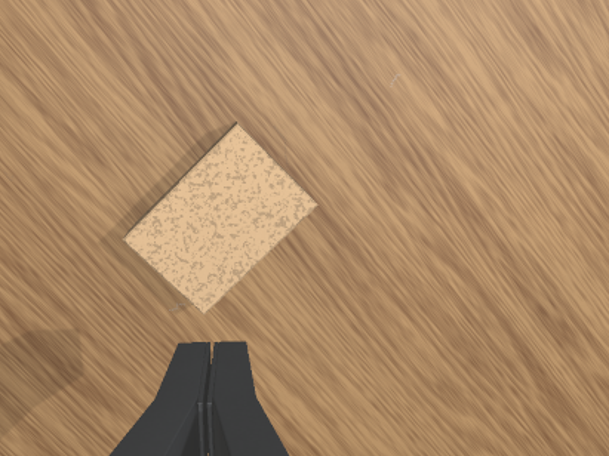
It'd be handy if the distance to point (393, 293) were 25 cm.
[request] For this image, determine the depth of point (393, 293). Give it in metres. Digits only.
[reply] 0.247
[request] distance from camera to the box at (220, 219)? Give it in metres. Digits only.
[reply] 0.209
